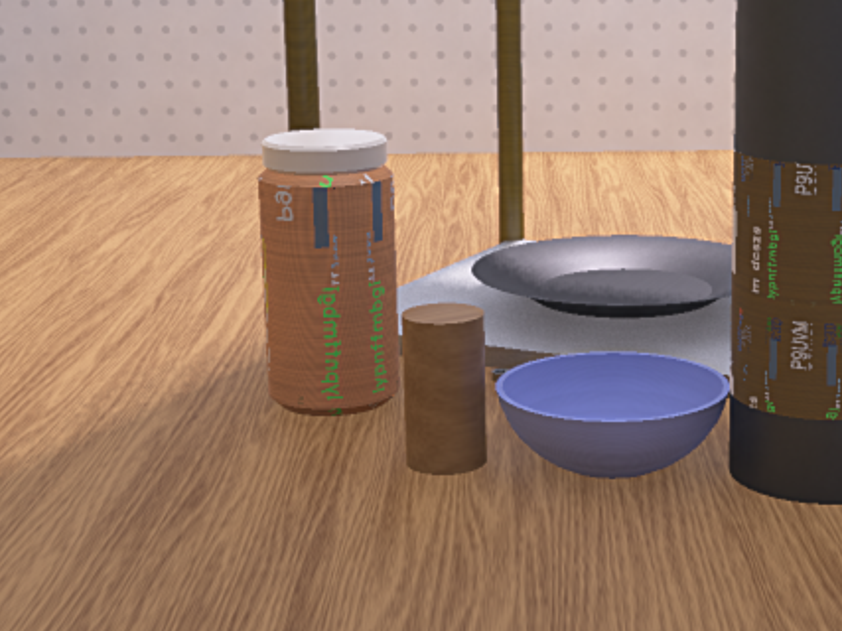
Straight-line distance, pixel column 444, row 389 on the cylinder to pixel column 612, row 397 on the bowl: 10.4cm.
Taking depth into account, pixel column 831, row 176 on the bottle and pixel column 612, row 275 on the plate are 40.7cm apart.
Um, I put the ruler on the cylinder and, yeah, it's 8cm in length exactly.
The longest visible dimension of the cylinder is 8cm.
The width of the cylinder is 3.7cm.
